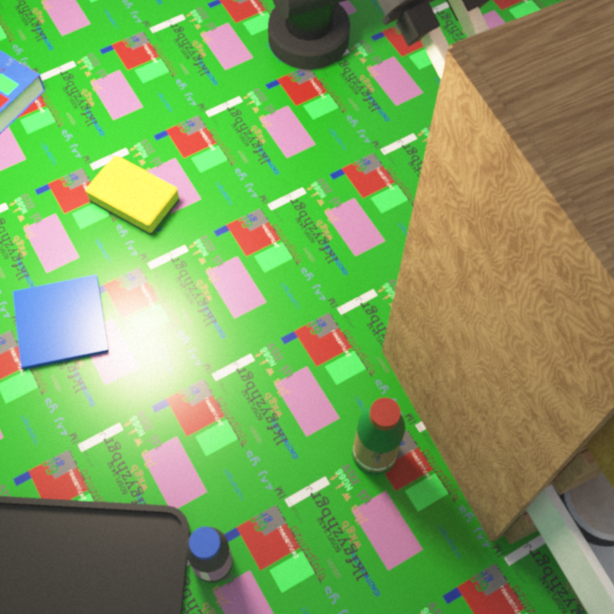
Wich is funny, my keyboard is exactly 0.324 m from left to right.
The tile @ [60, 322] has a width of 0.103 m.
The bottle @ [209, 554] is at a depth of 0.896 m.
